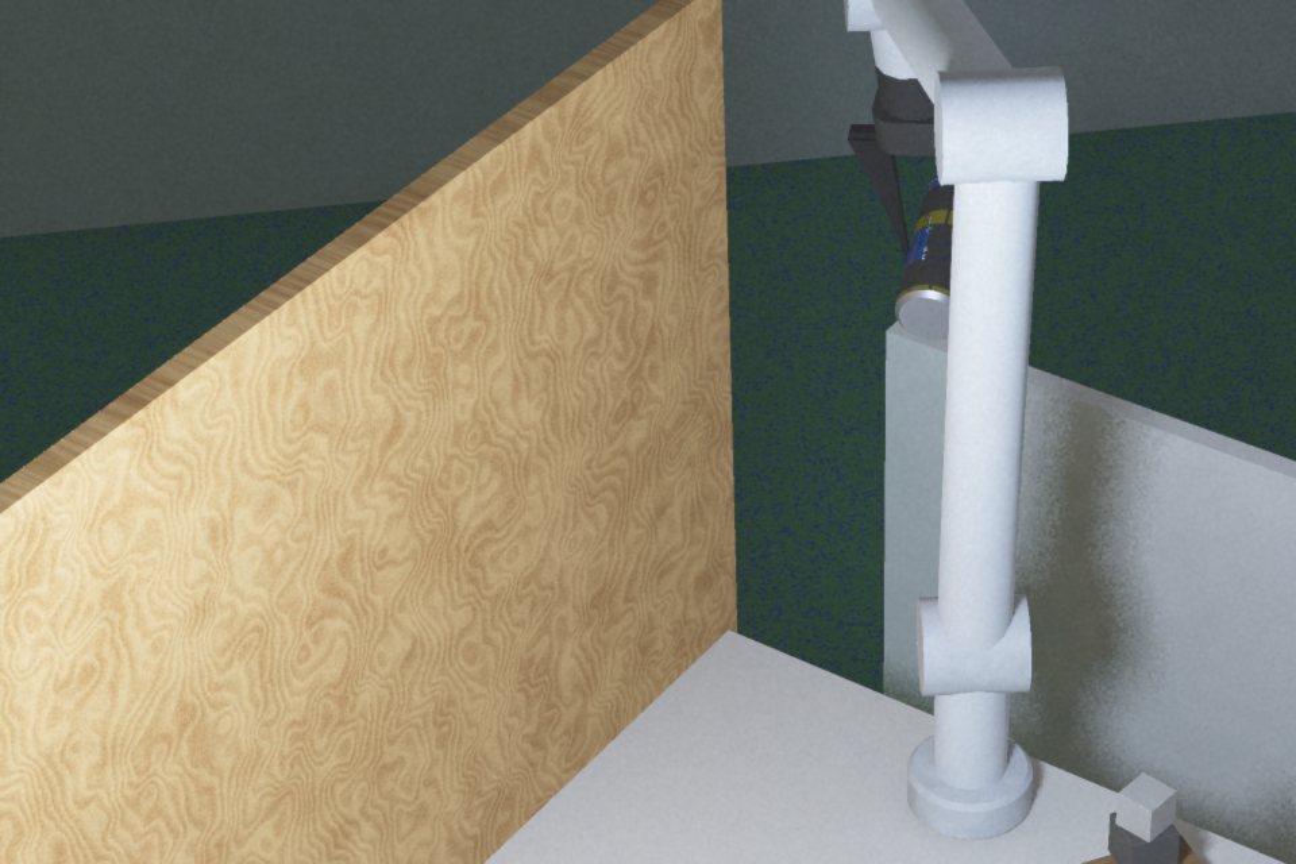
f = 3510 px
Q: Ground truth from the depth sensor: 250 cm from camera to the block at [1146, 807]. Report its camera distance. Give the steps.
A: Depth = 250.0 cm (your figure)
There's nothing to calculate: the depth is 250.0 cm.
